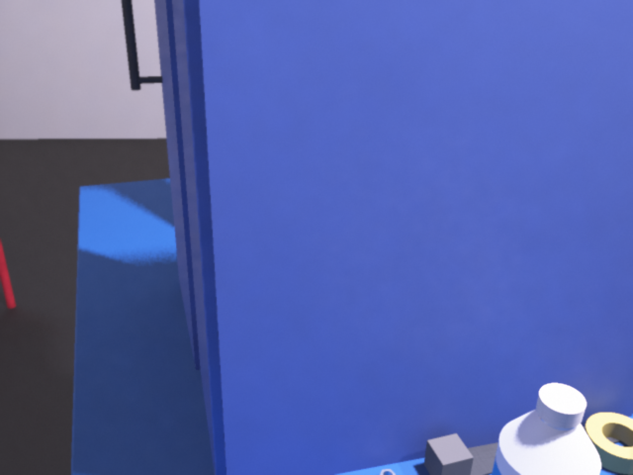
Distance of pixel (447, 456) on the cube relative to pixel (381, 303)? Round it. about 16 centimeters
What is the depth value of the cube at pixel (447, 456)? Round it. about 54 centimeters
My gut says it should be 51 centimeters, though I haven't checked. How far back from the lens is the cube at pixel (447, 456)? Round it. about 54 centimeters
